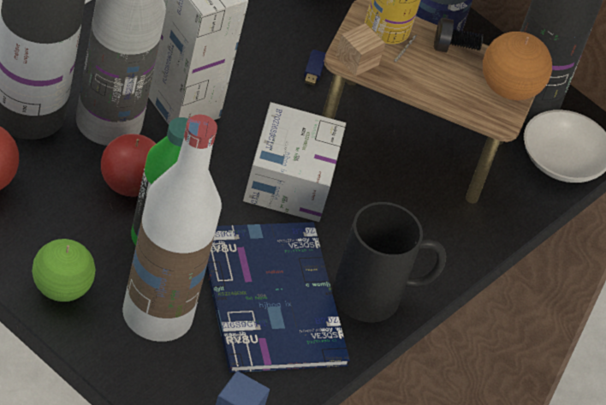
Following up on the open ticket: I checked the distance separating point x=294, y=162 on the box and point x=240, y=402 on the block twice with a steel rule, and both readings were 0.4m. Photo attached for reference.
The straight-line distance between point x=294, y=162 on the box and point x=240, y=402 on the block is 0.4m.
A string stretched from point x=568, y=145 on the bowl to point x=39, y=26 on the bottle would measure 0.83m.
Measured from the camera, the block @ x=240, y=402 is 3.07m away.
